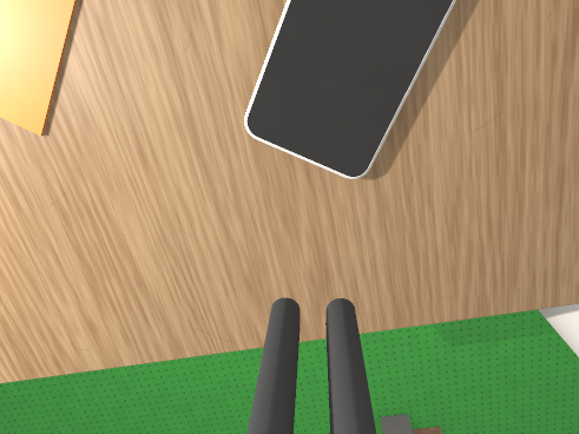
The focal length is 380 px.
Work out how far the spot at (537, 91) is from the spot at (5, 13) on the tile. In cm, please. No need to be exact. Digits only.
29
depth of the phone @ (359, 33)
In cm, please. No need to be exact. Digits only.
19
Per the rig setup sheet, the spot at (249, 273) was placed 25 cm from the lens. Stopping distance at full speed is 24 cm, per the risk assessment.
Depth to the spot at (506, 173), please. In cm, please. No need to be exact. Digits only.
21
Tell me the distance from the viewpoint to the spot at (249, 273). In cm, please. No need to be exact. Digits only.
25
